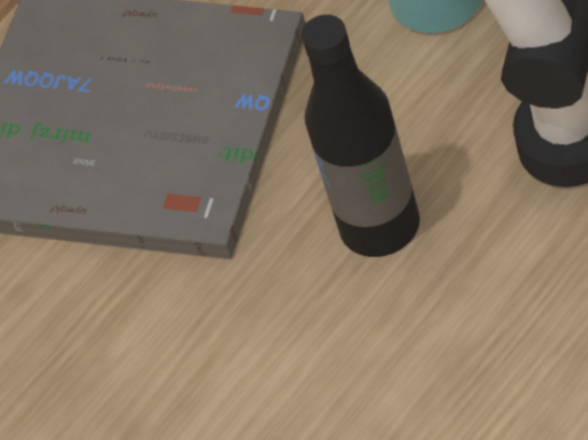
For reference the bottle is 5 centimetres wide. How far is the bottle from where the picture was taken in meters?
Around 1.8 metres.
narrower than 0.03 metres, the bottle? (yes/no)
No.
